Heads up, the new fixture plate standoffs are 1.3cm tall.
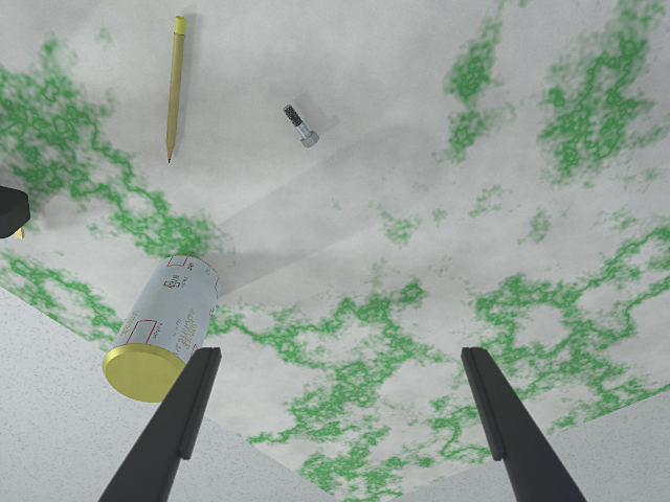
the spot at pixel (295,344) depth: 48.7cm
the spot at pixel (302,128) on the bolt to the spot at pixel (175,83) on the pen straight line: 9.8cm
